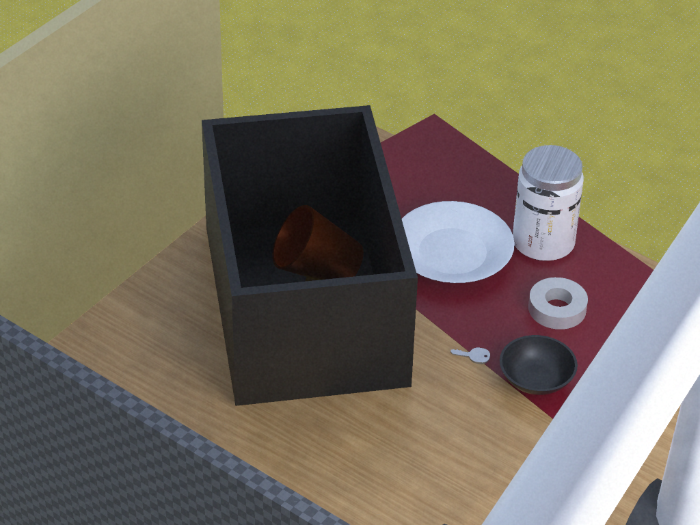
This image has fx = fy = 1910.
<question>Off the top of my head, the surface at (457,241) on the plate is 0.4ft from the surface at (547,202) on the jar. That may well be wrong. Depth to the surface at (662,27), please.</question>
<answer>about 13.6ft</answer>
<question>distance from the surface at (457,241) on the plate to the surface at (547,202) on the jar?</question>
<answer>about 0.5ft</answer>
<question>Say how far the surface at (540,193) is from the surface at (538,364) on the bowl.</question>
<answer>about 0.7ft</answer>
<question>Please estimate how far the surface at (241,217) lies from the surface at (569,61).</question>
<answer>about 6.1ft</answer>
